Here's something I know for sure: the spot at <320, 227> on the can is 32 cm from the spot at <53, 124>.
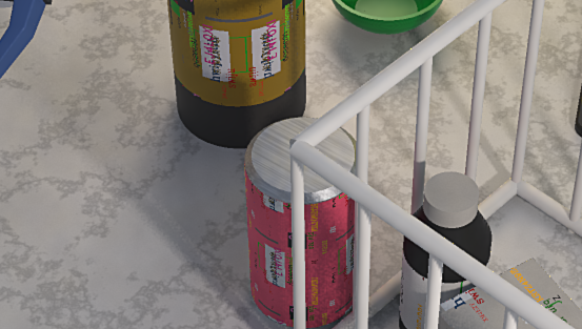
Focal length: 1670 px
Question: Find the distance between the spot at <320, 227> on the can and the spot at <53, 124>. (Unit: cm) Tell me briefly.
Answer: 32 cm, going by the figure you gave.

